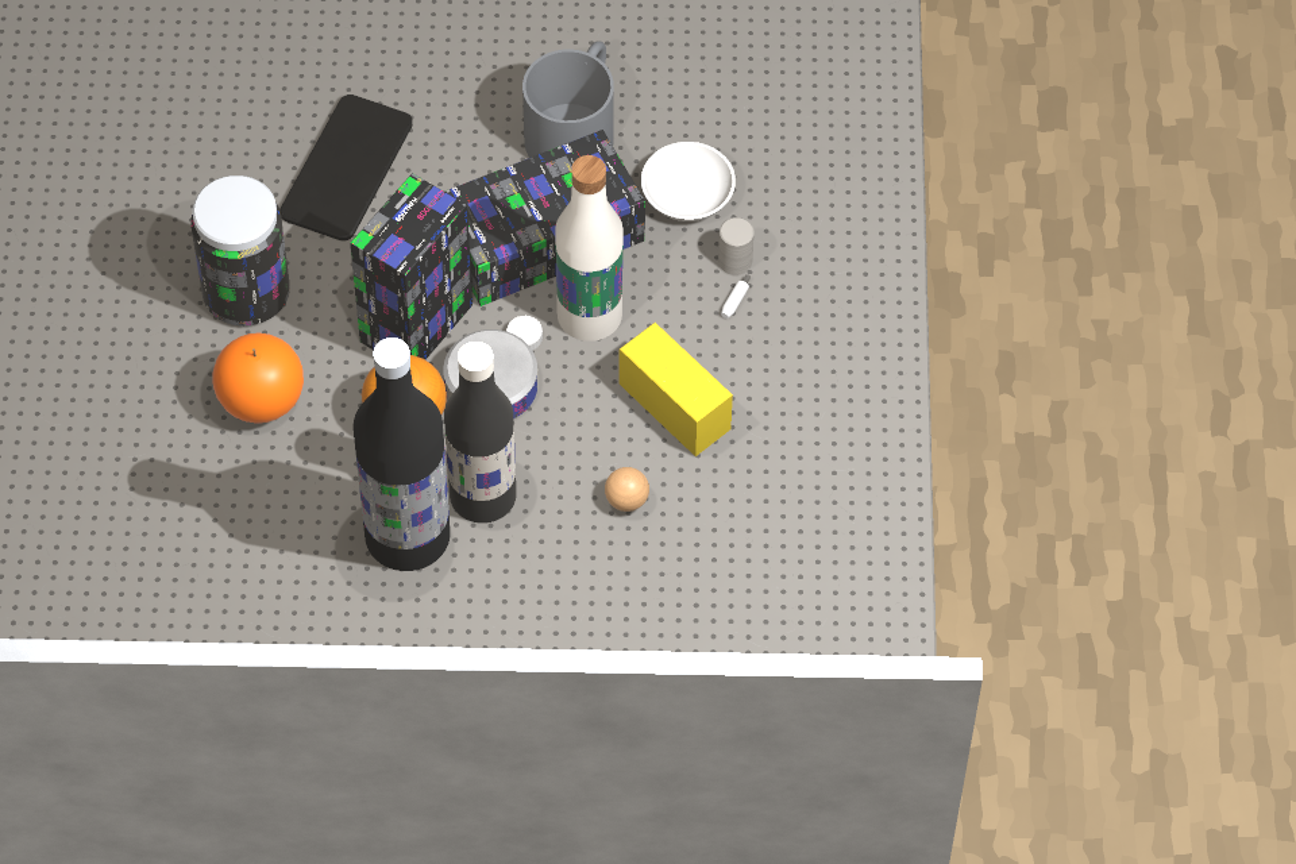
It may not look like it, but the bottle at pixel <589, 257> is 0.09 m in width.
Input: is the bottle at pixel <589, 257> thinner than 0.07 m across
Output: No.
